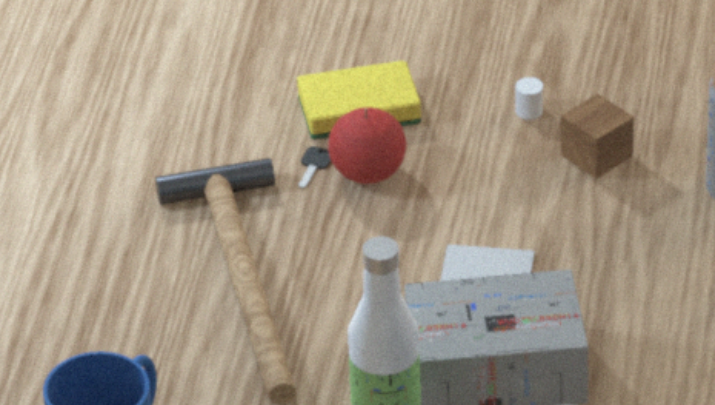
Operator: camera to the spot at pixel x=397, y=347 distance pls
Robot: Around 3.4m.
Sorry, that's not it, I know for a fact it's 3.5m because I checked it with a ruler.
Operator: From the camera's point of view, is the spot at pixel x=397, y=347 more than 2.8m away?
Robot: Yes.
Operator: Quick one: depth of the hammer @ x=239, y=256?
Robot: Around 3.8m.
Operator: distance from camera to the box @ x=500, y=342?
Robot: Around 3.6m.
